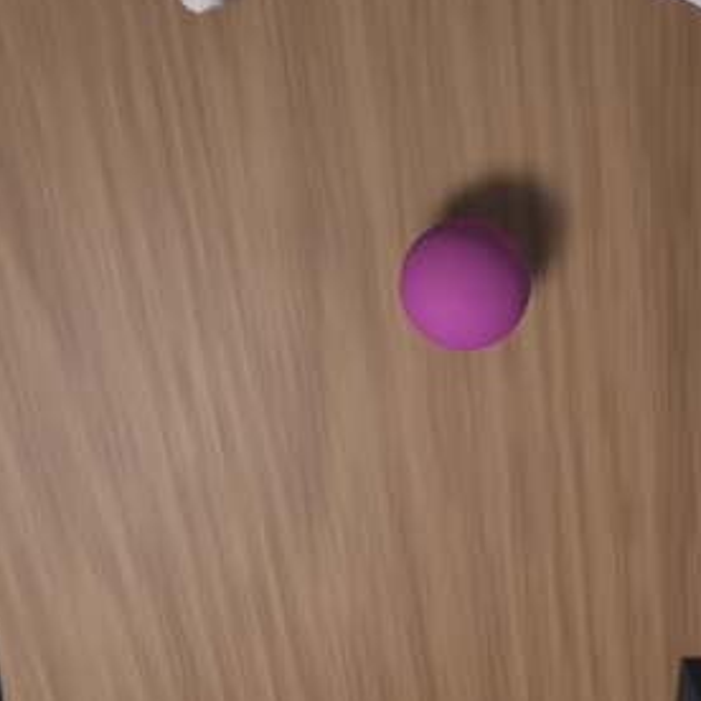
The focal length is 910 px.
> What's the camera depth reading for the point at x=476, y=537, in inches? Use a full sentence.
The camera is separated from the point at x=476, y=537 by 18.1 in.
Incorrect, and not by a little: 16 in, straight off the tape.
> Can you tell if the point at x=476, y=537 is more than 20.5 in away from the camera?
no
